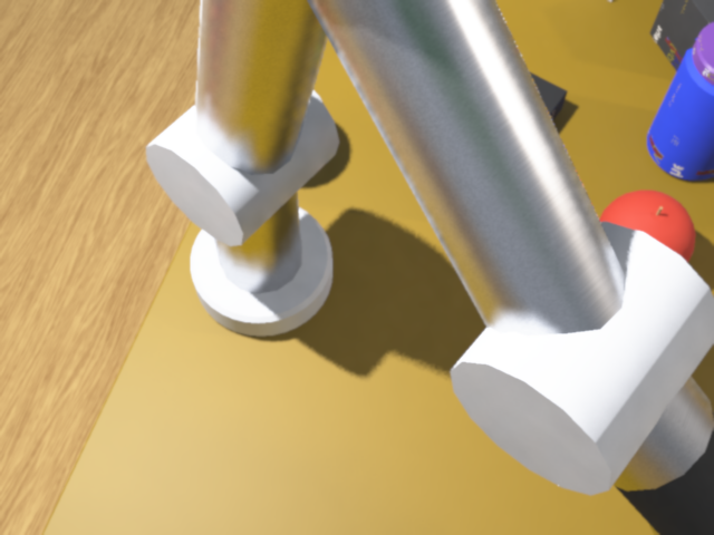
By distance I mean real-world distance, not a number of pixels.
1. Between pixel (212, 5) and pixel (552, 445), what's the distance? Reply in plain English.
About 27.7 cm apart.
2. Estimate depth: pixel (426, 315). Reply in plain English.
81.4 cm.
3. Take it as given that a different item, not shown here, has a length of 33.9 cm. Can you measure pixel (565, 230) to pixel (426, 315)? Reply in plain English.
40.8 cm or so.
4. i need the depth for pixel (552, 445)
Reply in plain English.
Looks like 44.4 cm.
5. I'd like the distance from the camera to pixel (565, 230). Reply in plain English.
Depth: 41.2 cm.
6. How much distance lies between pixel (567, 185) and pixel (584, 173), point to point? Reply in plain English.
Around 49.5 cm, point to point.
